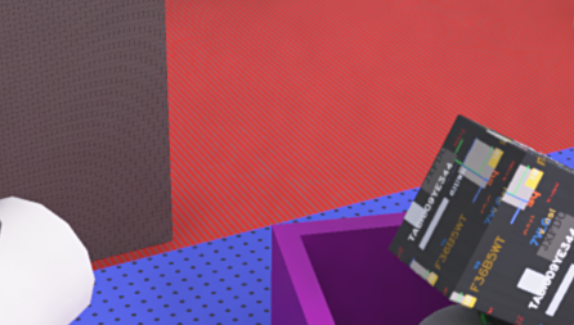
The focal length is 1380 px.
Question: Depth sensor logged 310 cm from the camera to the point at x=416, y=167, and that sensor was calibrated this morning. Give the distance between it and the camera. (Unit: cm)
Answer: That's 310 cm.

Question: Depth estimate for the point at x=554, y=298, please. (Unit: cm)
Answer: Depth: 75.6 cm.

